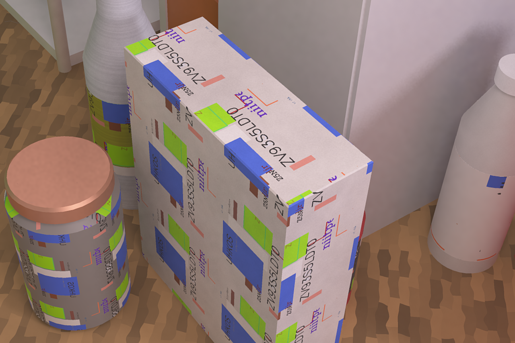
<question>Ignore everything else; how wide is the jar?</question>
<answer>7 cm or so.</answer>
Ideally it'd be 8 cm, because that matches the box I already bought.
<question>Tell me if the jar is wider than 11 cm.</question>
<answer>No.</answer>
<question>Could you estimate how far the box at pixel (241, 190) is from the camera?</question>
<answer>It's roughly 46 cm from the lens.</answer>
